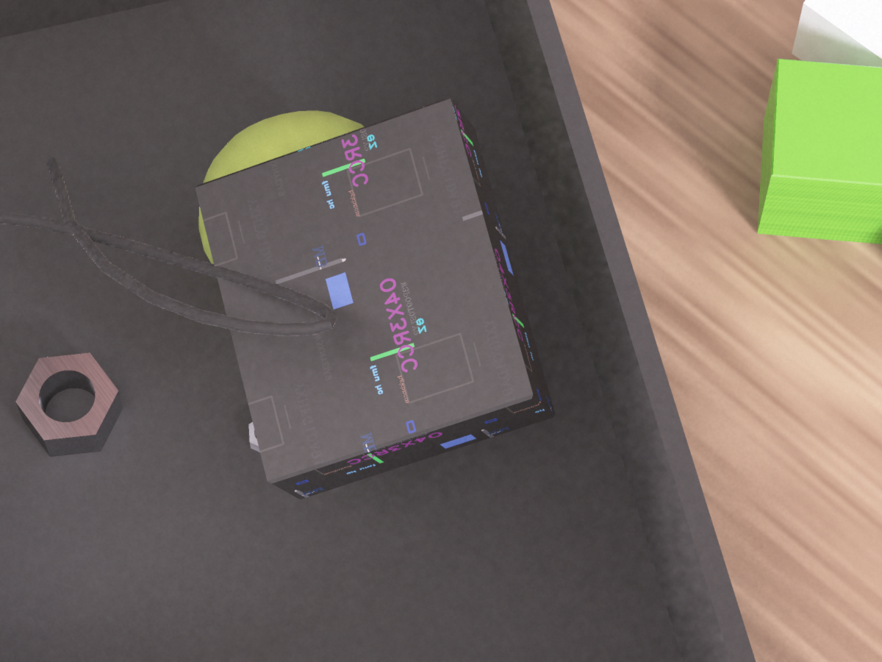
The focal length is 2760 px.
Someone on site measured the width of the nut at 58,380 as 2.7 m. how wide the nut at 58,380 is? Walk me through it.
2.7 m can't be right, so I'll go by the picture.
Distance from the camera ~ 79.3 cm
Edges: (33, 432), (107, 376)
Size in pixels = sqrt((107 - 33)**2 + (432 - 376)**2) = 93 px
True size = distance from the camera * size in pixels / focal length = 79.3 * 93 / 2760 = 2.7 cm
